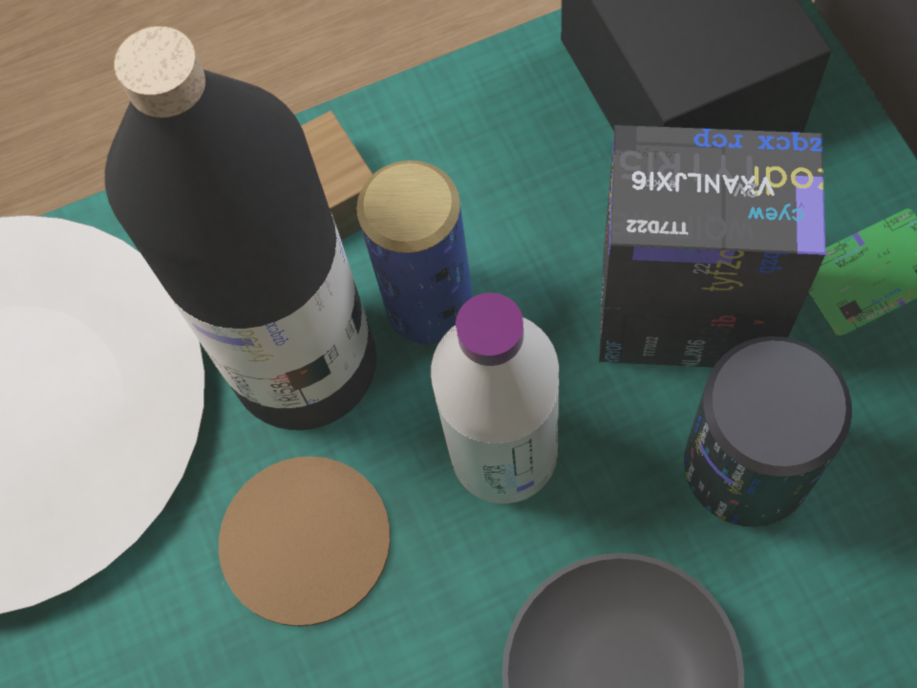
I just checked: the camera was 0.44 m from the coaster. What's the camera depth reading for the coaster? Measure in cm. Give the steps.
Depth ≈ 44.0 cm, as given
There's nothing to calculate: the depth is 44.0 cm.
